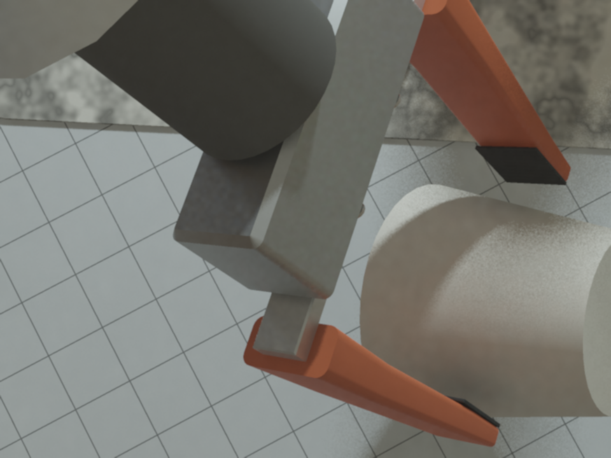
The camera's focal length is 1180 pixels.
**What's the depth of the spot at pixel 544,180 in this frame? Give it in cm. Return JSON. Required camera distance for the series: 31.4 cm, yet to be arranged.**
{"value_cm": 41.8}

